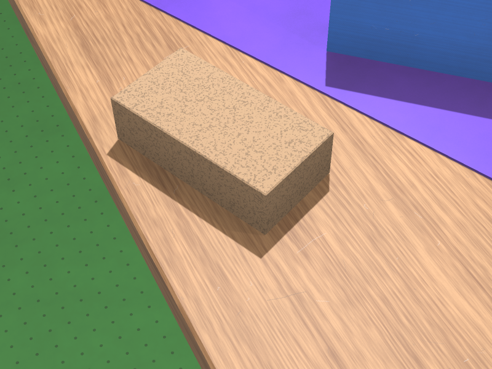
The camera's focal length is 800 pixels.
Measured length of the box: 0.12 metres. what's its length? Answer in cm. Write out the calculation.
Actual span ≈ 12.0 cm (as stated)
Answer: 12.0 cm
